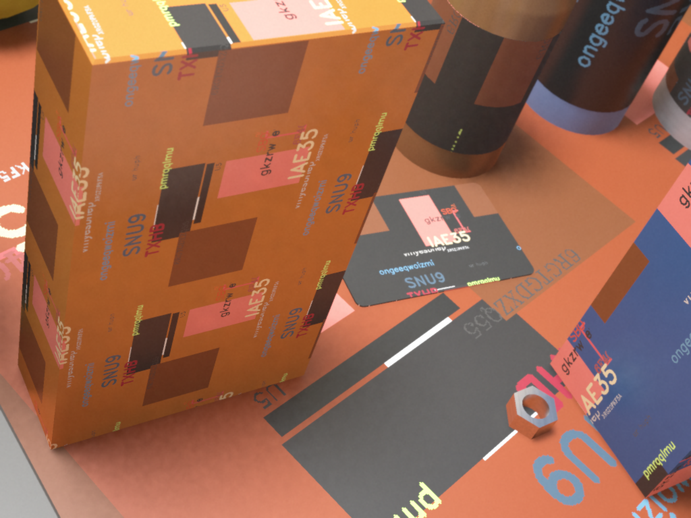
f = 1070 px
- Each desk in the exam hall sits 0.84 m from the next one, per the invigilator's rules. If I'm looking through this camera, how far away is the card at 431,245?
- approximately 0.445 m
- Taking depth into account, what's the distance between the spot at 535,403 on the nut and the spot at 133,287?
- approximately 0.174 m
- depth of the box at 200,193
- approximately 0.276 m
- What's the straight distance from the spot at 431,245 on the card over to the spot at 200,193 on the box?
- approximately 0.185 m
